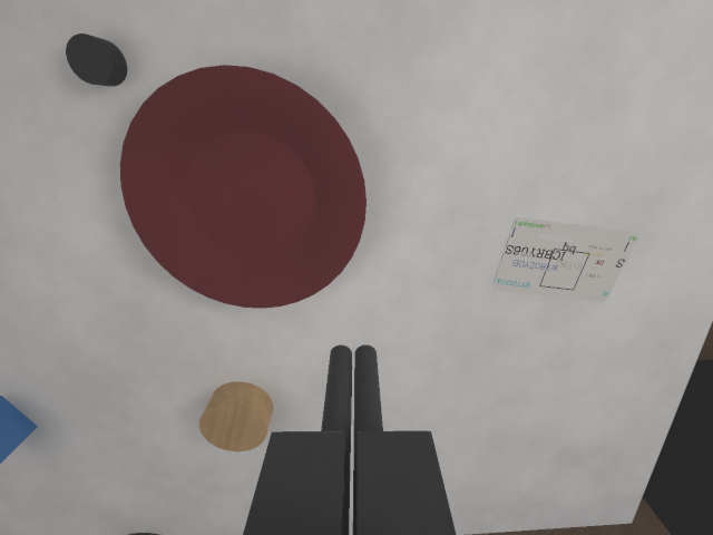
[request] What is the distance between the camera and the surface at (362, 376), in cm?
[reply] That's 10.7 centimeters.
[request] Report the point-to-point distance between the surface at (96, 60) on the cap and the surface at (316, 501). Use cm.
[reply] approx 22.1 centimeters
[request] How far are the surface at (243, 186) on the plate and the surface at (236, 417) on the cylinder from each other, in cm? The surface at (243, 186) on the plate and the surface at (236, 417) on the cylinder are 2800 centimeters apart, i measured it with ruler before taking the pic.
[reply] I think there's been a mix-up: it looks like 17.5 centimeters, not 2800 centimeters.
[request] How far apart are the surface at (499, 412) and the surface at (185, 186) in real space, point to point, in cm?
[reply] Roughly 30 centimeters.
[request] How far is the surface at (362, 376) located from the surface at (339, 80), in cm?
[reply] 16 centimeters
